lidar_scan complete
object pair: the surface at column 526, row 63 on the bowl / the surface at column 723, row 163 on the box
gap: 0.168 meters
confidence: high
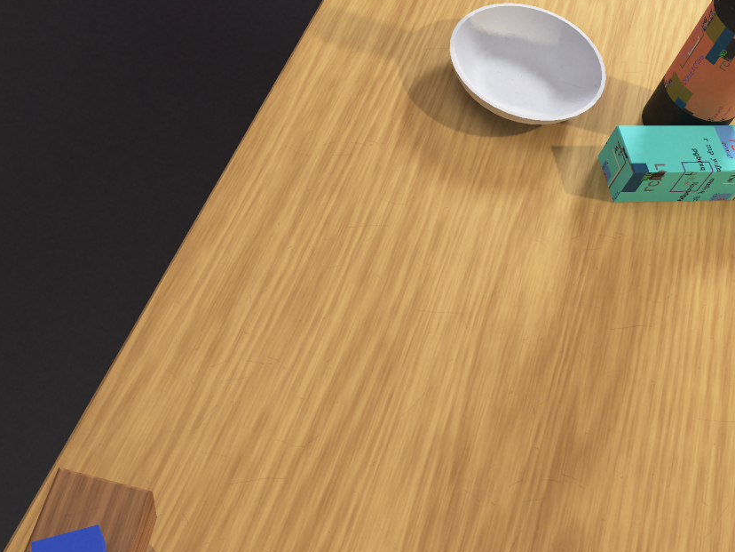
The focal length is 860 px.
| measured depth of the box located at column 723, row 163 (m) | 0.614 |
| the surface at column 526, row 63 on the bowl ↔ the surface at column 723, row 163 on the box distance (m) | 0.168 |
